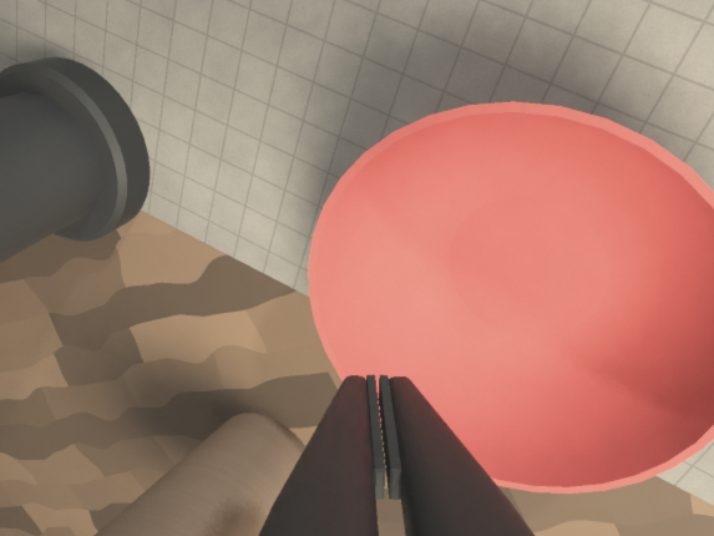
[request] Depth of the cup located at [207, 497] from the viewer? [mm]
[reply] 300 millimetres
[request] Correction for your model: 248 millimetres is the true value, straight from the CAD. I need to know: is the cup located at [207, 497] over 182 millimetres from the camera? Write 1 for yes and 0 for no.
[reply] 1
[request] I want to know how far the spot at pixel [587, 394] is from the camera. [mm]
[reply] 214 millimetres
